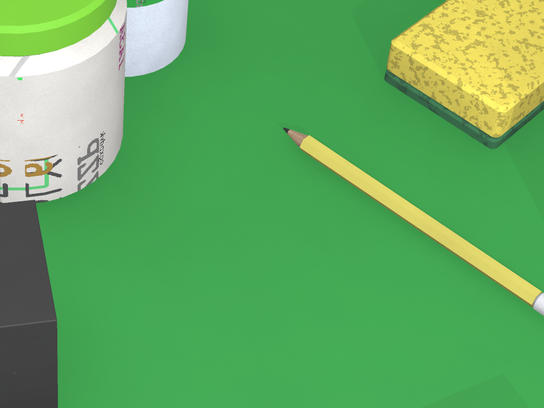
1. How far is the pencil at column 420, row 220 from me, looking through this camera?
0.666m
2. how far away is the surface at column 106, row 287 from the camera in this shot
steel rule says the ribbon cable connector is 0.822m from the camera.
0.635m
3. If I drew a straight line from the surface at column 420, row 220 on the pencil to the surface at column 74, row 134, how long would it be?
0.147m
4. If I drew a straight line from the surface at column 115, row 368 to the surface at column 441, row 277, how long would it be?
0.14m
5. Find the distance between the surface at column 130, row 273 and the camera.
0.642m
